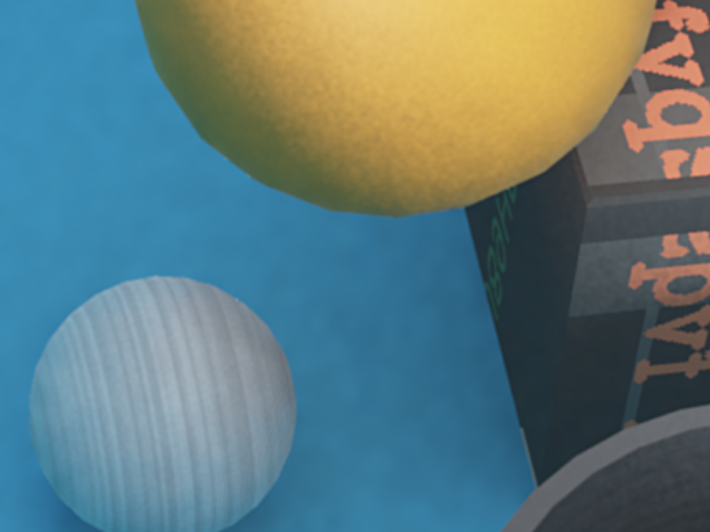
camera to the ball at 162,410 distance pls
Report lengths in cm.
34.9 centimetres

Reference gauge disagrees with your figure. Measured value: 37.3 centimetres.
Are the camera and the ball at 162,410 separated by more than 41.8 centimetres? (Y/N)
N

